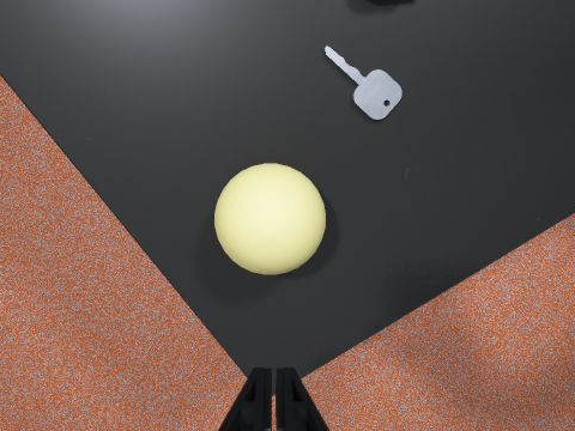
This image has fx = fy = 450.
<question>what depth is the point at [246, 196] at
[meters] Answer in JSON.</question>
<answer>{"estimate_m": 0.242}</answer>
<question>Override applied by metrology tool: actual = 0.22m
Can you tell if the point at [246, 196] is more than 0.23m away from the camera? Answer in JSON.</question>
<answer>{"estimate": false}</answer>
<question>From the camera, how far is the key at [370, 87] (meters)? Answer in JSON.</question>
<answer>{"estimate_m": 0.257}</answer>
